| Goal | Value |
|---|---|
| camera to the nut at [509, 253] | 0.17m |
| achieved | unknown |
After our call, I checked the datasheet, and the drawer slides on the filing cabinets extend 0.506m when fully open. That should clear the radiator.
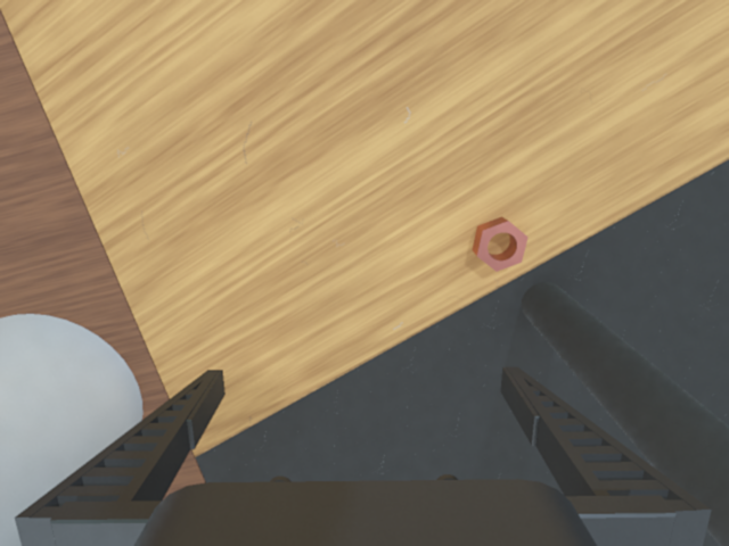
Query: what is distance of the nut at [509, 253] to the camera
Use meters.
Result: 0.192m
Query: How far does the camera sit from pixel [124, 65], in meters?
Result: 0.175m
